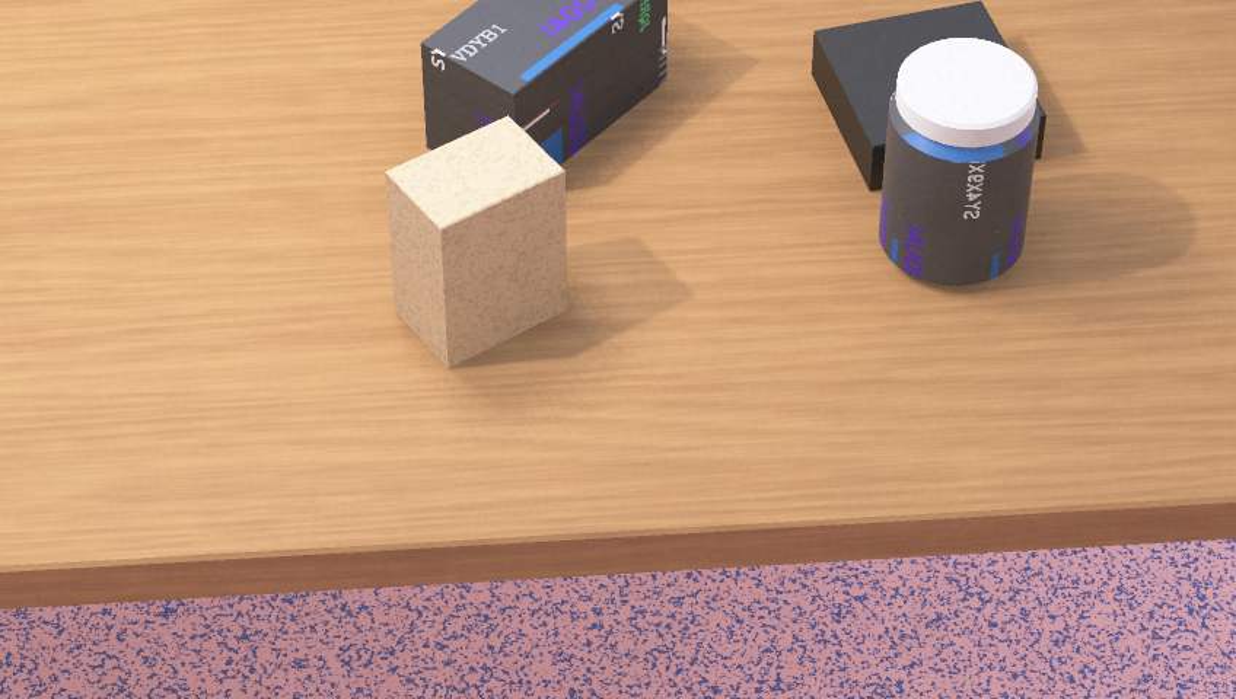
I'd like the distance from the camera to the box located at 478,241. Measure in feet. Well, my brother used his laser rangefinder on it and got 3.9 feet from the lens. 3.9 feet
